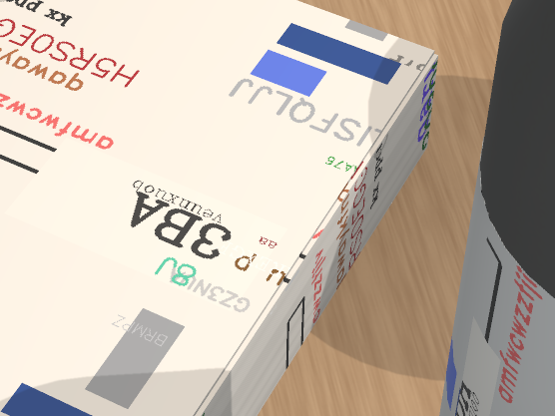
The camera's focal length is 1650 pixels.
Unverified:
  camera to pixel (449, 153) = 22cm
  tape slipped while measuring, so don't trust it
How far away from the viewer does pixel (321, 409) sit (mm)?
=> 347 millimetres.
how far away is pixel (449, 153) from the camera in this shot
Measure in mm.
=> 393 millimetres.
